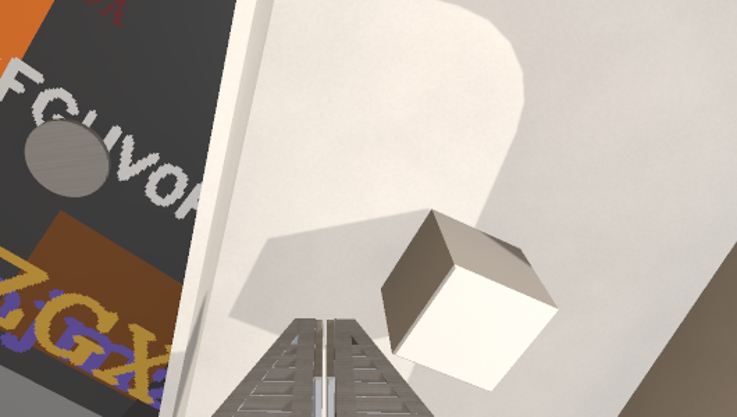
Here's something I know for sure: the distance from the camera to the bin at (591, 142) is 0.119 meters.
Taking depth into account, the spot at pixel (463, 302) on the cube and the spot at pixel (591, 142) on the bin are 0.044 meters apart.
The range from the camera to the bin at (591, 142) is 0.119 meters.
